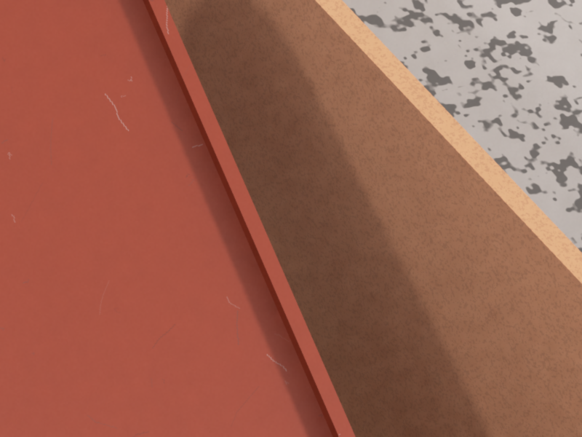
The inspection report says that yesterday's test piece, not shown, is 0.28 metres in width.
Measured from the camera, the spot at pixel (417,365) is 0.51 metres away.
